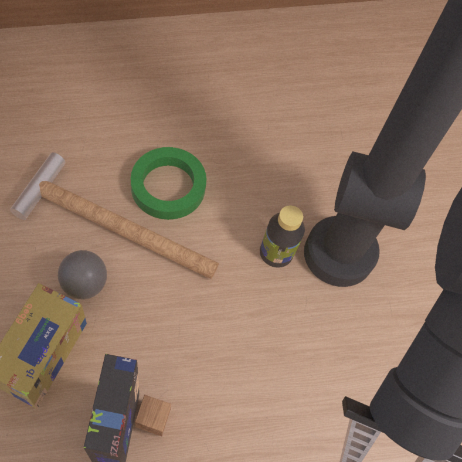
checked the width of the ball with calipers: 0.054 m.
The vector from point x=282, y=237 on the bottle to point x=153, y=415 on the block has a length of 0.234 m.
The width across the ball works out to 0.054 m.
